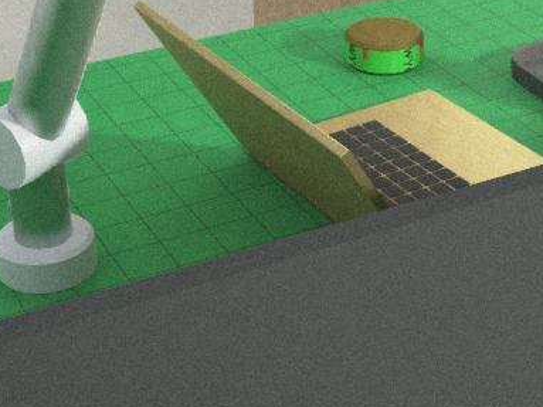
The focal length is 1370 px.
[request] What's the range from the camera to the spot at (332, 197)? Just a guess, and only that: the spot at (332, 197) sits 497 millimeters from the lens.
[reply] 1089 millimeters.
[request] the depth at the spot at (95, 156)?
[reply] 1302 millimeters.
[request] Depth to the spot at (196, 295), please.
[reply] 733 millimeters.
